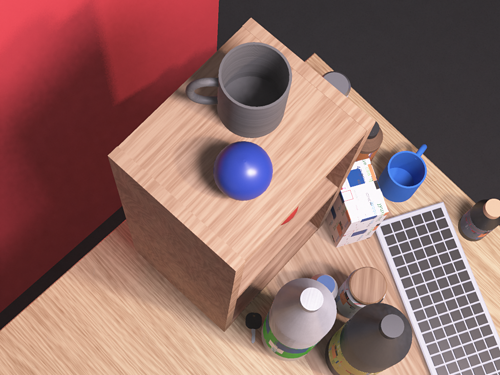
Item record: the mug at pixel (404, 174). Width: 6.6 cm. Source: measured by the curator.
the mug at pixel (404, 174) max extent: 11 cm.
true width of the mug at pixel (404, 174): 6.6 cm.
